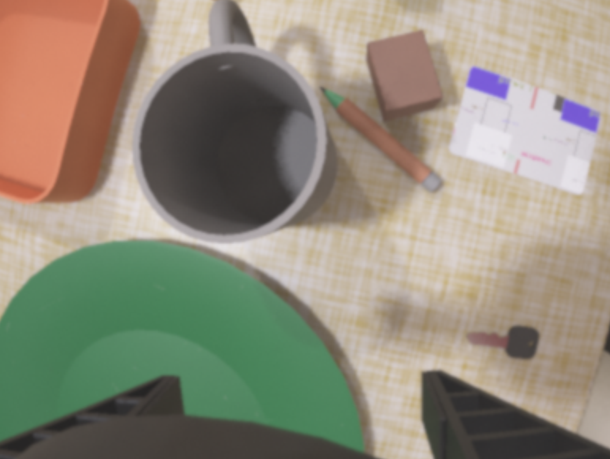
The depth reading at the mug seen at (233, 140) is 0.29 metres.
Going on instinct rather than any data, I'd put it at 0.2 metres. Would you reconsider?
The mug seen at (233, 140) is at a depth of 0.29 metres.
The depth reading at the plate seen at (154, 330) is 0.3 metres.
